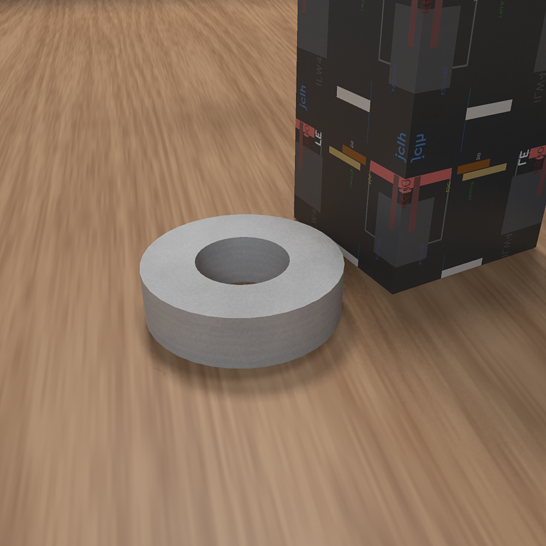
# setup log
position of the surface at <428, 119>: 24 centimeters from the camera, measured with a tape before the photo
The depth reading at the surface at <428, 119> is 24 centimeters.
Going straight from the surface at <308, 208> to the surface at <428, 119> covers 9 centimeters.
